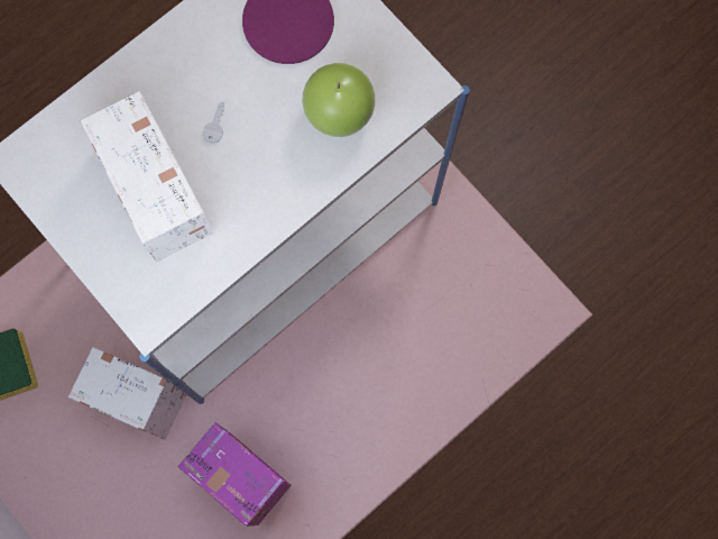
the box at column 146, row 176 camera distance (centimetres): 96.8
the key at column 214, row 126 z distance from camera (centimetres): 105.2
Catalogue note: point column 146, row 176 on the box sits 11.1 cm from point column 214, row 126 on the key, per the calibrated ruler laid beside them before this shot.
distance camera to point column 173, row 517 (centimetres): 135.6
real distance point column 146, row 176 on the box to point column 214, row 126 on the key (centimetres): 11.1
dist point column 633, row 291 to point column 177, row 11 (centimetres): 145.1
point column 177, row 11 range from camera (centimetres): 107.9
